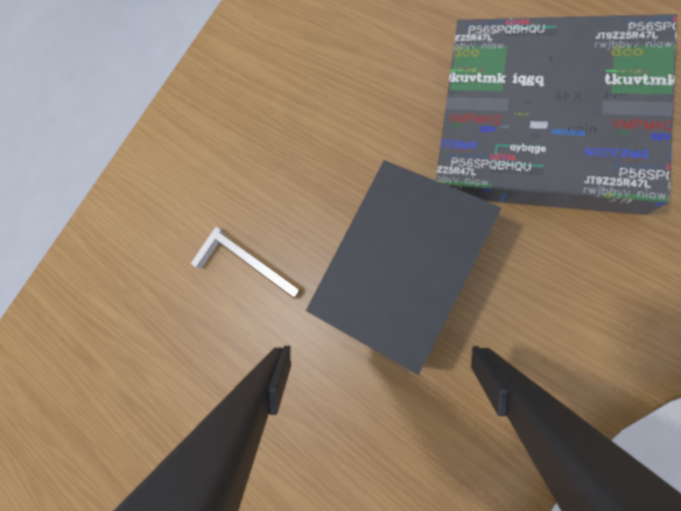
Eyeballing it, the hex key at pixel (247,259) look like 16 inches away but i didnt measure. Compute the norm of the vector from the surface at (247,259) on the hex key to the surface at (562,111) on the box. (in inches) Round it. 6 inches.
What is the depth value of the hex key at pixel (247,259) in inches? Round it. 8 inches.
